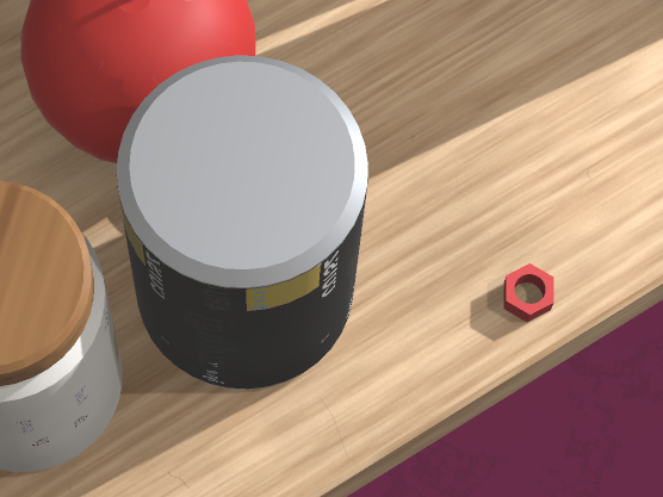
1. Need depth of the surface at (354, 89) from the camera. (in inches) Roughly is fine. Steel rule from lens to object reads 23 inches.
23 inches
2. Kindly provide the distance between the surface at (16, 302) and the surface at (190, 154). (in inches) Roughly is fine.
2 inches
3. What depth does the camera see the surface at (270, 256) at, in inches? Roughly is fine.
19 inches
